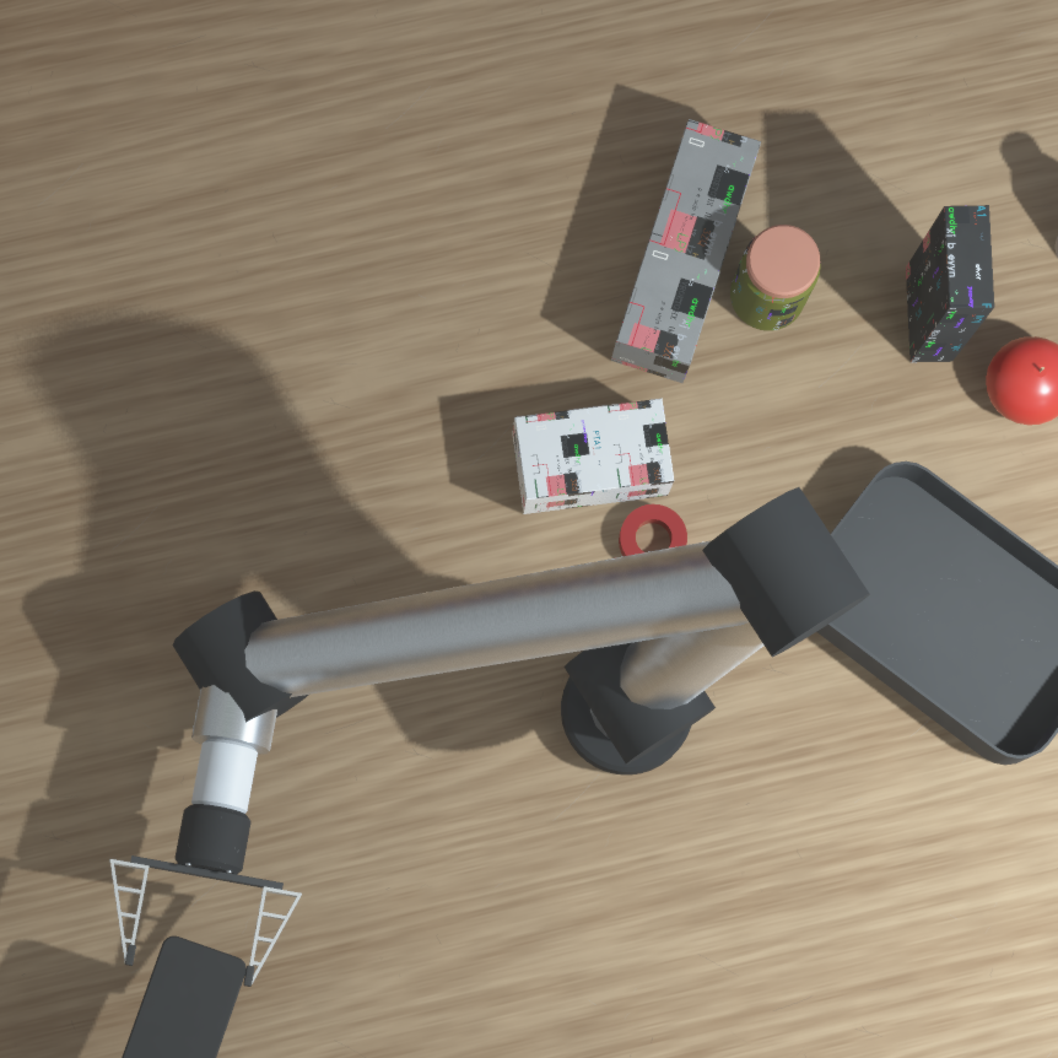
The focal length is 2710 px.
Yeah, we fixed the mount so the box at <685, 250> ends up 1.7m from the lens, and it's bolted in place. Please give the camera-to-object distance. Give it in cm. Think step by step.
Depth = 170.0 cm (your figure)
So the depth is 170.0 cm.
